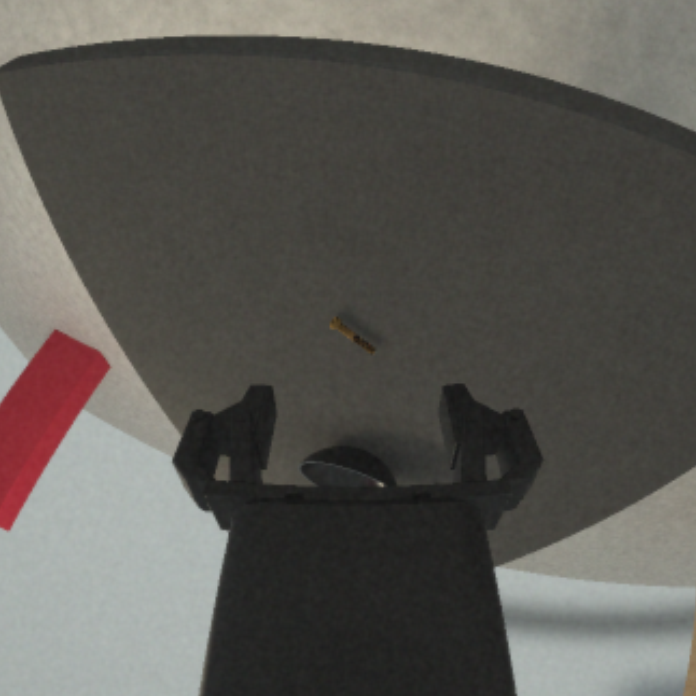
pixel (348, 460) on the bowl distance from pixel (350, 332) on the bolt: 6.5 inches.
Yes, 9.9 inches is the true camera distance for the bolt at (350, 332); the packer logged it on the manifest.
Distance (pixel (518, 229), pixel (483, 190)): 0.9 inches.
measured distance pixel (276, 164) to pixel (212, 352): 8.1 inches.
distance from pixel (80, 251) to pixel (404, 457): 13.1 inches.
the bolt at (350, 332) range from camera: 9.9 inches.
